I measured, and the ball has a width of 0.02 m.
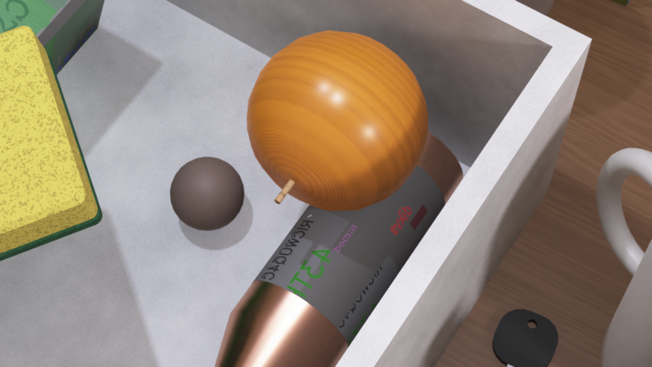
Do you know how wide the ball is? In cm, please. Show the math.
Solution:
Real size ≈ 2.0 cm, as given
So the width is 2.0 cm.
